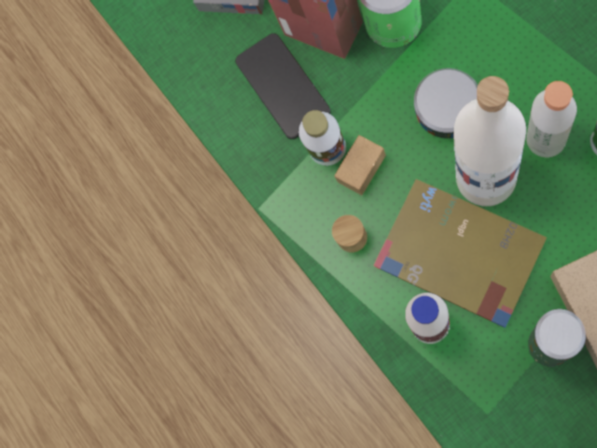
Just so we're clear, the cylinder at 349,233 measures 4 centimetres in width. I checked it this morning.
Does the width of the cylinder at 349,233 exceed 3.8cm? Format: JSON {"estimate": true}
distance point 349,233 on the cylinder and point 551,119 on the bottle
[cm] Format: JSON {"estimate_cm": 30.6}
